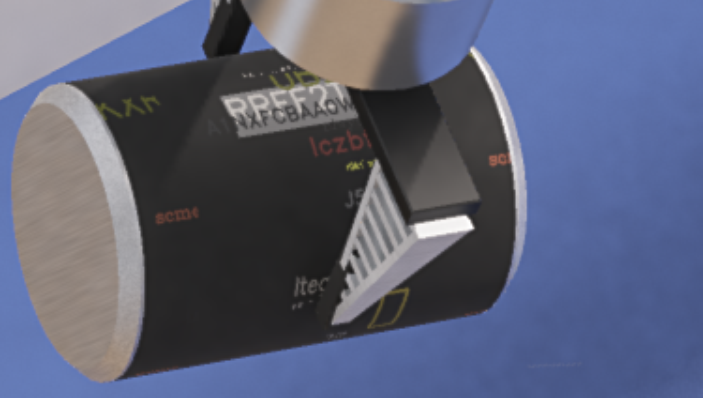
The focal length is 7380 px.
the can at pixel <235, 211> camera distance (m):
1.78
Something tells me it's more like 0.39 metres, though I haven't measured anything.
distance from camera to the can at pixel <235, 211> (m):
1.78
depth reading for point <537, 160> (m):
2.2
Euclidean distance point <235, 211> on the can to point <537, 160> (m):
0.42
